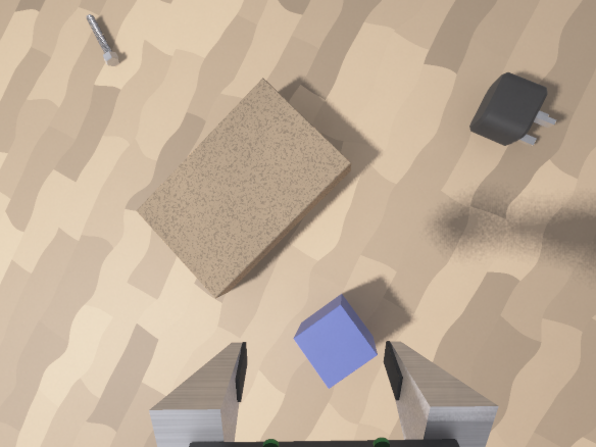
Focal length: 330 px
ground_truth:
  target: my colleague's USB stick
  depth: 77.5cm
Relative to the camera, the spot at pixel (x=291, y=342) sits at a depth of 30.8cm.
